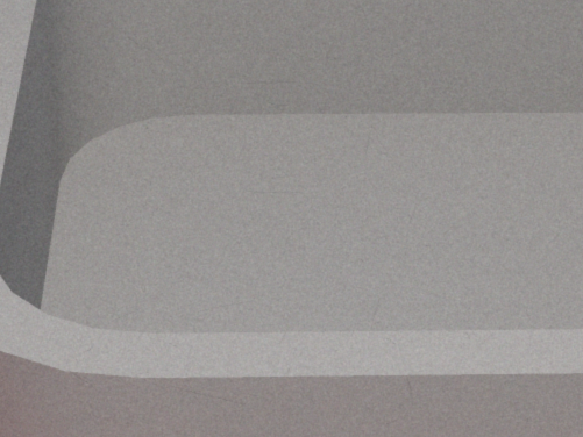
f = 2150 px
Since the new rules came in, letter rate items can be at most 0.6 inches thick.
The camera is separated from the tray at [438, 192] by 12.8 inches.
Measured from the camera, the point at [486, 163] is 13.1 inches away.
